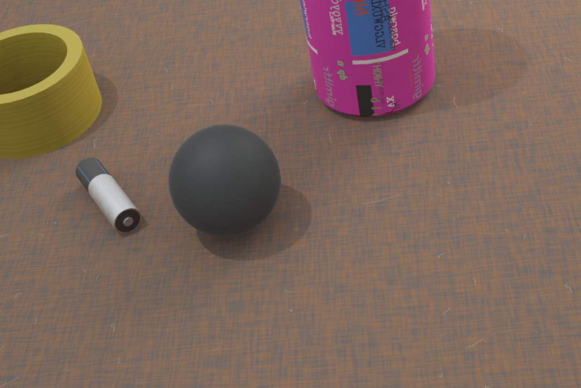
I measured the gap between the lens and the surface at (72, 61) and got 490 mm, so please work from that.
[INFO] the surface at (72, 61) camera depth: 490 mm
